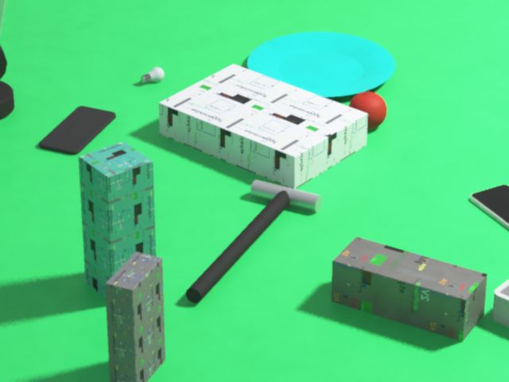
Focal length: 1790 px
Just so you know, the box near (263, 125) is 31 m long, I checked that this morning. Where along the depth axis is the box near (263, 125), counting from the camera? 286 cm from the camera.
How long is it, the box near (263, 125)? Roughly 31 cm. The 31 m figure must have the wrong number or unit.
